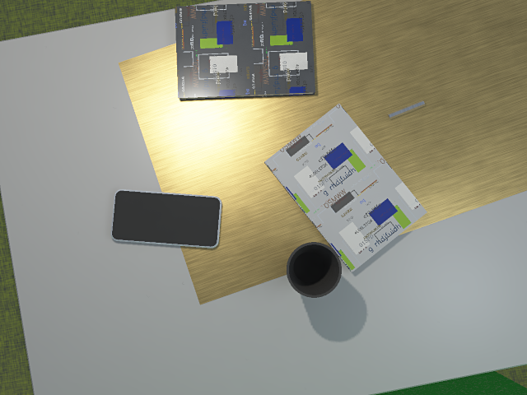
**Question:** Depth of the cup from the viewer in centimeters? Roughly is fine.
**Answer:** Approximately 89 cm.

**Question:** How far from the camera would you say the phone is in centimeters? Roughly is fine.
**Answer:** Approximately 89 cm.

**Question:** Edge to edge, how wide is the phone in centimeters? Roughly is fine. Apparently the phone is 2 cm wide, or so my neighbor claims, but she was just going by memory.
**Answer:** Approximately 7 cm.

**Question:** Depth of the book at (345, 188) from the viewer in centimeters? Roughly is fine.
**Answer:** Approximately 89 cm.

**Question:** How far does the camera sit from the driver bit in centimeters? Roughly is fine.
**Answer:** Approximately 90 cm.

